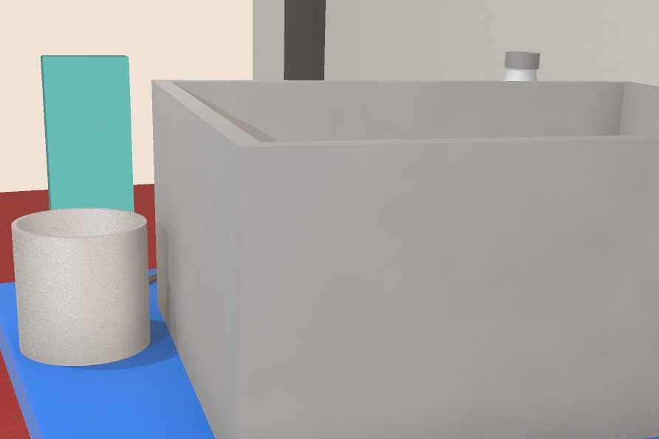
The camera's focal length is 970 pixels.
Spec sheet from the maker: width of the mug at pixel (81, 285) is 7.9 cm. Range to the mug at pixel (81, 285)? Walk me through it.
Actual size ≈ 7.9 cm, as given
Endpoints: (15, 289), (147, 283)
Size in pixels = √((147 - 15)² + (289 - 283)²) = 132 px
Depth = focal length × actual size / size in pixels = 970 × 7.9 / 132 = 58.1 cm
